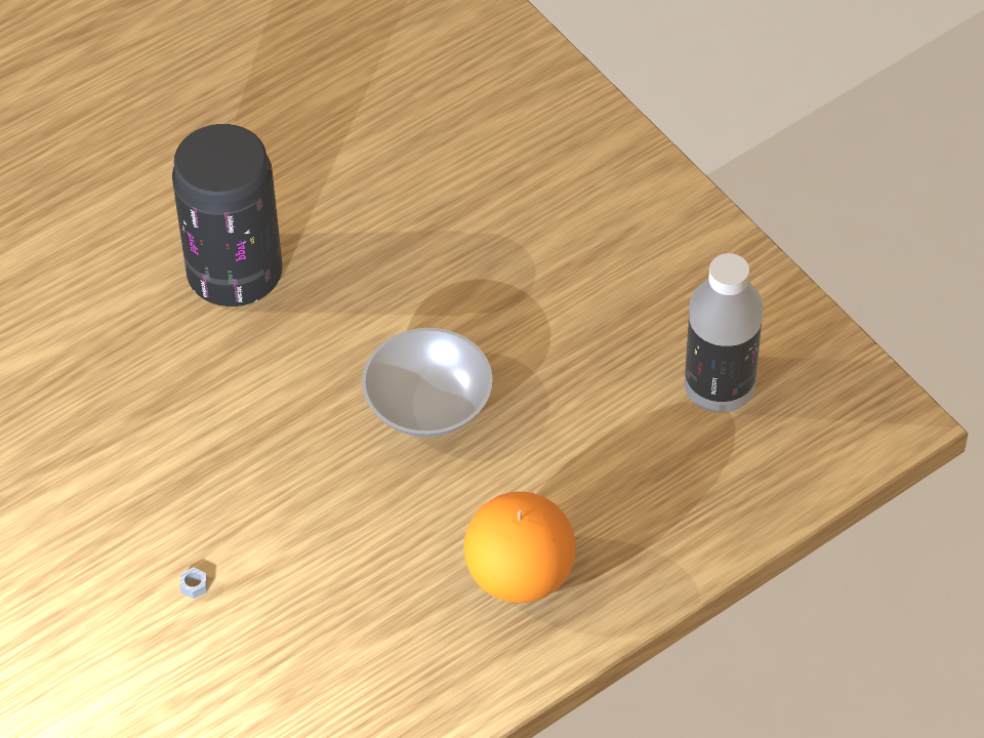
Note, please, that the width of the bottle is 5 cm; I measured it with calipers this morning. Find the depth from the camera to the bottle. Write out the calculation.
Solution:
Real span = 5.0 cm (given)
Edge pixels: (688, 330), (760, 335)
Span in pixels = √((760 − 688)² + (335 − 330)²) = 72 px
Focal length ≈ 3080 px
Depth = focal length × real span / span in pixels = 3080 × 5.0 / 72 = 213.9 cm
